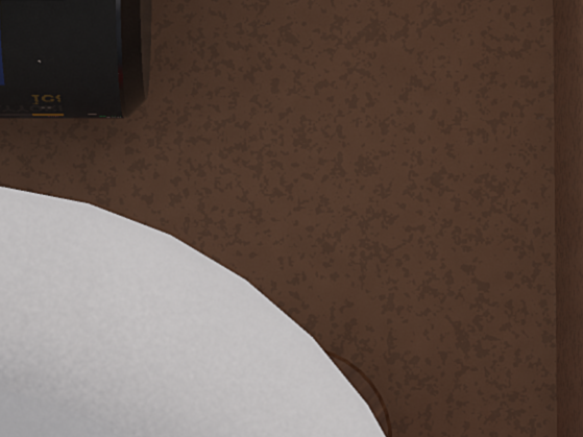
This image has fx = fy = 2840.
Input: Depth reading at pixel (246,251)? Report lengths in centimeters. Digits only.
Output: 65.8
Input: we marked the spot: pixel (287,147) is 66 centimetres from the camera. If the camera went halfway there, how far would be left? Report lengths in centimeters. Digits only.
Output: 33
